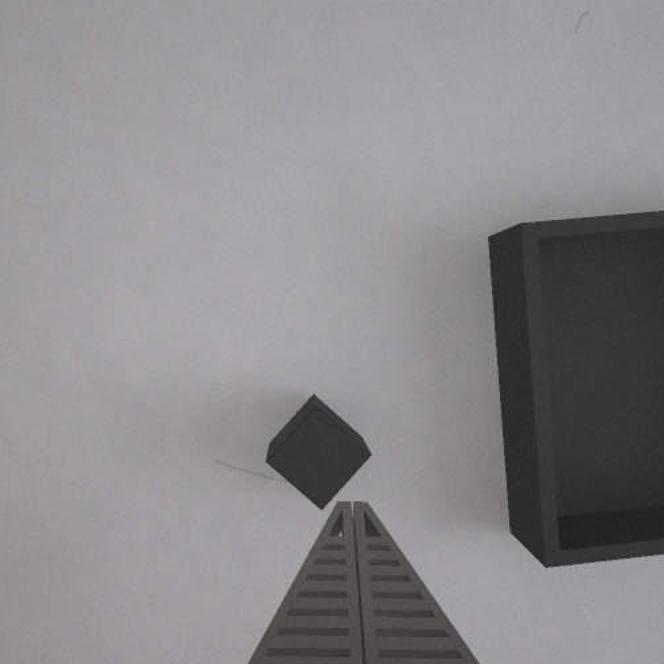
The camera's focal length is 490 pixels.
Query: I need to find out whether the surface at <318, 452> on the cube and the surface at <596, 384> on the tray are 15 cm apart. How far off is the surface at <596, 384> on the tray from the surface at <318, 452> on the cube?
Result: ~12.6 cm.
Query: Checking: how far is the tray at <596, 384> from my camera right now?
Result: ~21.6 cm.
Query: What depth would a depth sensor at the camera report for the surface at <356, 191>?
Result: ~20.9 cm.
